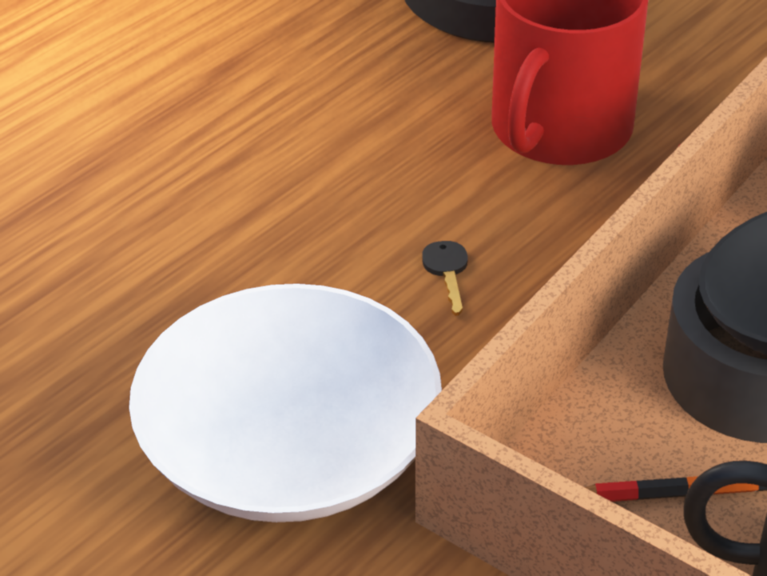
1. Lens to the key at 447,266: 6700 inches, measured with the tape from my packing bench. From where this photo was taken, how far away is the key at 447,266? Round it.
About 37 inches, going by the photo. Is 6700 inches a typo?
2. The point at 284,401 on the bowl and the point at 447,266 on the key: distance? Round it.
5 inches.
